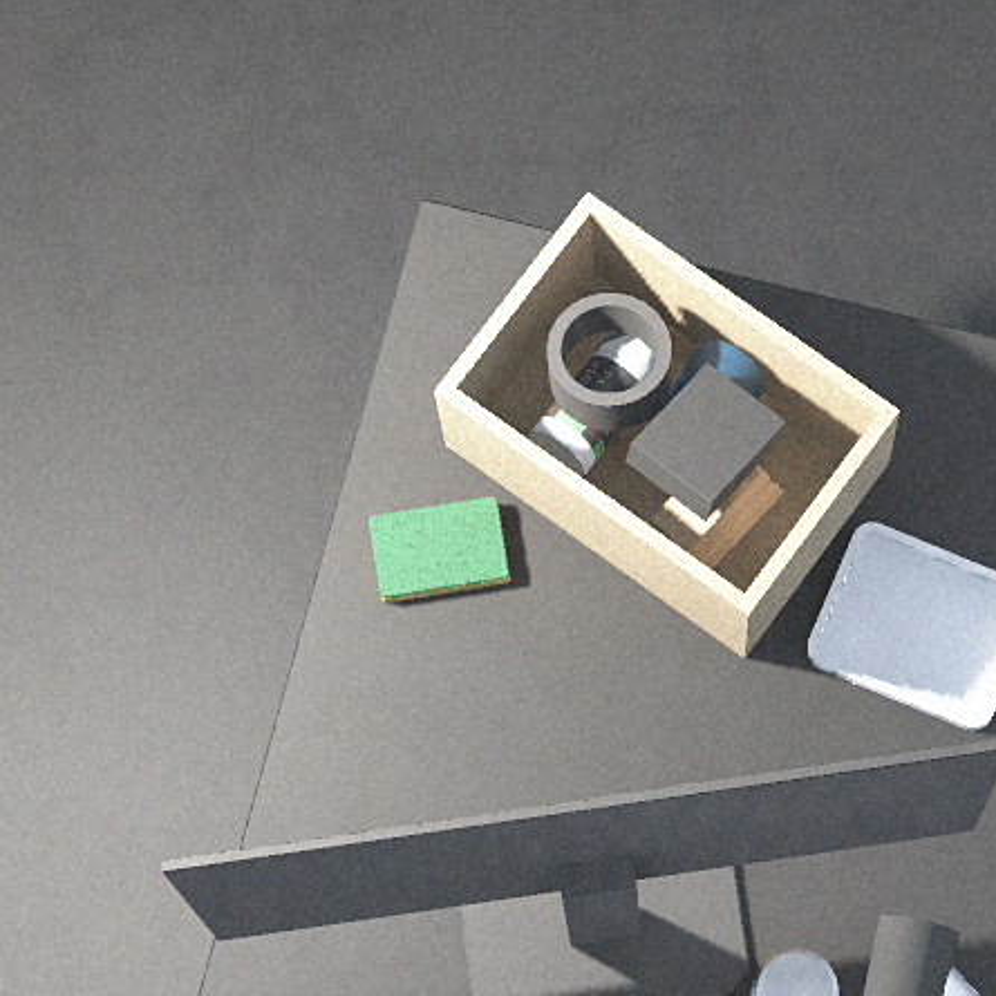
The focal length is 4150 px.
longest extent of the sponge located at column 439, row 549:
0.1 metres.
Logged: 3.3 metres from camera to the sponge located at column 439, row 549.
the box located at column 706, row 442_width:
0.1 metres.
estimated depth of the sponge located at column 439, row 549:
3.3 metres.
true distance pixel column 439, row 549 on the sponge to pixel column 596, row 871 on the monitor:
0.41 metres.
